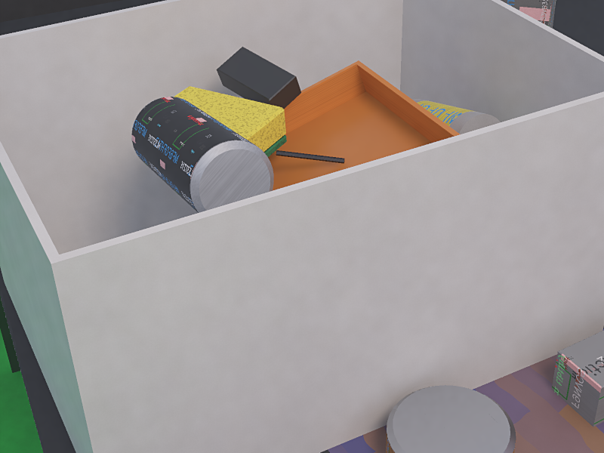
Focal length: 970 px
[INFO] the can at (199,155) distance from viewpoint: 566 mm
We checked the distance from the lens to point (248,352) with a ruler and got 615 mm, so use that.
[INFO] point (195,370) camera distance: 601 mm
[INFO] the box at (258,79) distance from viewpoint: 789 mm
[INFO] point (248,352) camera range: 615 mm
